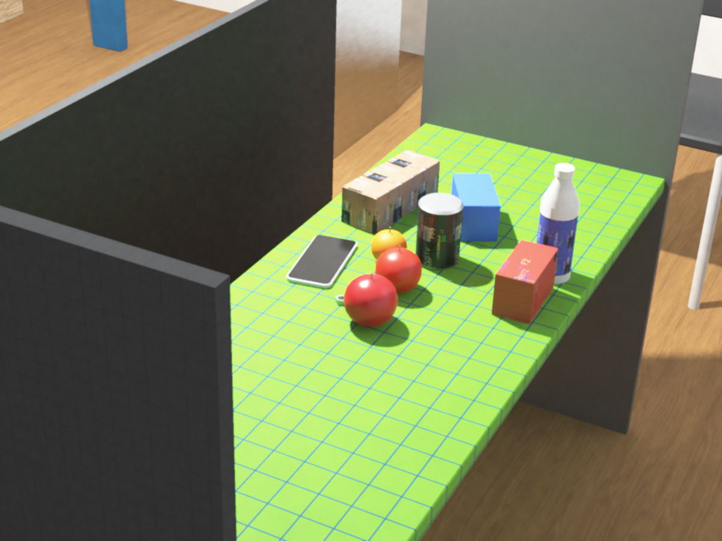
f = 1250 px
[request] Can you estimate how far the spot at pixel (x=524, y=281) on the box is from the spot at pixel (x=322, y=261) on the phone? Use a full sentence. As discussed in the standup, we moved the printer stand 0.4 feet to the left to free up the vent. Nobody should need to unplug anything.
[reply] The straight-line distance between the spot at pixel (x=322, y=261) on the phone and the spot at pixel (x=524, y=281) on the box is 1.2 feet.
